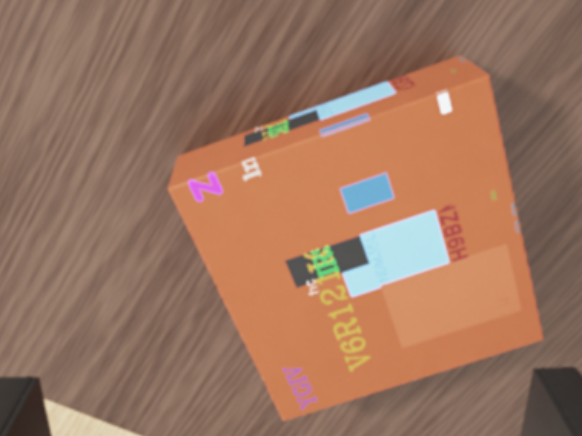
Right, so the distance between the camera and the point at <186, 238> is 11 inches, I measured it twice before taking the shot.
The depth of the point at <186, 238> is 11 inches.
